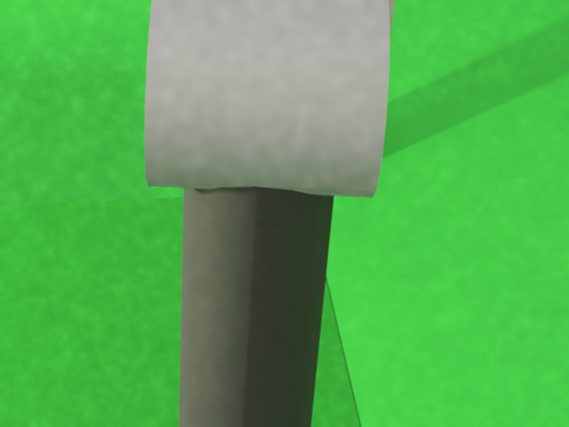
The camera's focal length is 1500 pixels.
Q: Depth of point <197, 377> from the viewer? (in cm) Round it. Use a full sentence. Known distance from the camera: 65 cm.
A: Relative to the camera, point <197, 377> sits at a depth of 65 cm.
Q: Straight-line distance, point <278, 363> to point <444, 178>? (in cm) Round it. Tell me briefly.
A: Straight-line distance, point <278, 363> to point <444, 178>: 139 cm.
